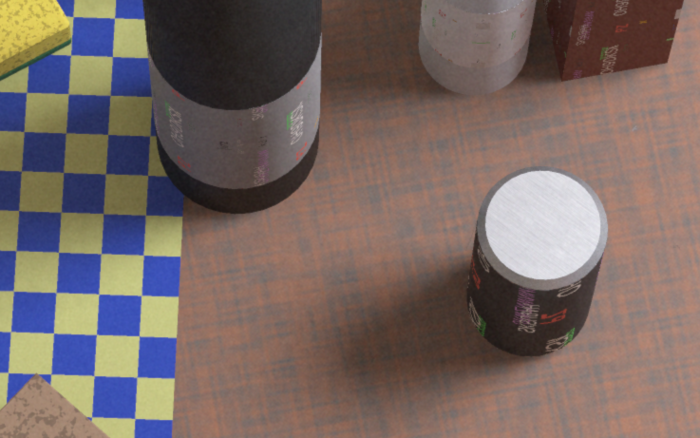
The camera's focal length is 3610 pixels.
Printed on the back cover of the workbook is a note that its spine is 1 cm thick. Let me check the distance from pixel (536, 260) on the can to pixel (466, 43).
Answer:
15 cm
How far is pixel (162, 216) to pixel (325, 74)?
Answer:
12 cm
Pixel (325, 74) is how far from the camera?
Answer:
197 cm
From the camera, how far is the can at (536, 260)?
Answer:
181 cm
